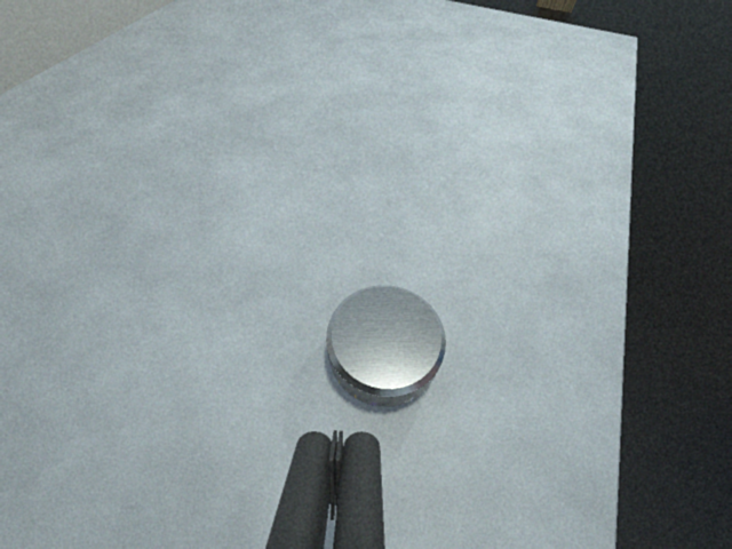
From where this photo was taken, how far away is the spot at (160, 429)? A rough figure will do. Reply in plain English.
The distance from the camera to the spot at (160, 429) is 0.25 metres.

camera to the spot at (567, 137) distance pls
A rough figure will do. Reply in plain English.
The spot at (567, 137) has a depth from the camera of 0.44 metres.

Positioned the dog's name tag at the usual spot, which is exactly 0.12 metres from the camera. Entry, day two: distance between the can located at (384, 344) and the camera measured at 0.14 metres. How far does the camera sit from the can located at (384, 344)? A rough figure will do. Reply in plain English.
The can located at (384, 344) sits 0.14 metres from the camera.

